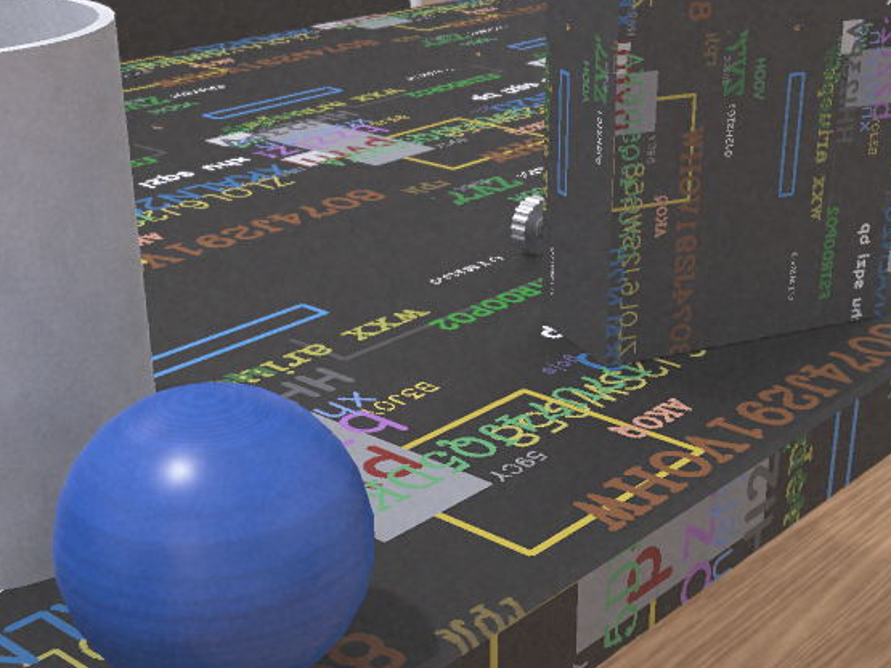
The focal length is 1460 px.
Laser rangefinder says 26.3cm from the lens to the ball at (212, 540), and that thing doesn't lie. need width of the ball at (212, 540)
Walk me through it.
Depth ~ 26.3 cm, as given
Edge pixels: (99, 653), (325, 427)
Size in pixels = sqrt((325 - 99)**2 + (653 - 427)**2) = 320 px
True size = depth * size in pixels / focal length = 26.3 * 320 / 1460 = 5.8 cm
